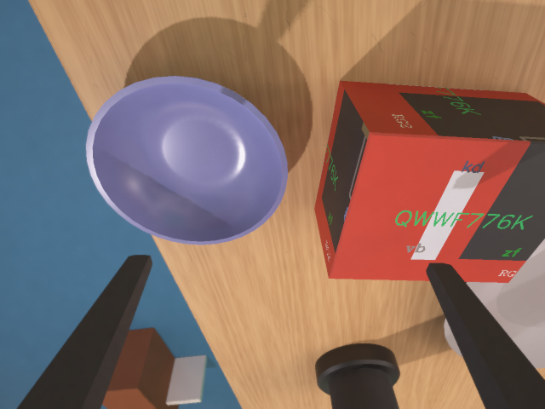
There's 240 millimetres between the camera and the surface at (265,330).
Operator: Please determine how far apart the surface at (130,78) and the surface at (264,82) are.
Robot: About 51 millimetres.
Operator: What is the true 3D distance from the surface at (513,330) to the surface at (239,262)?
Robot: About 211 millimetres.
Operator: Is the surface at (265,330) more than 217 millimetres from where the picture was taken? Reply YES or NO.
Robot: YES.
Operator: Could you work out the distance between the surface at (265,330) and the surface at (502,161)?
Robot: About 190 millimetres.
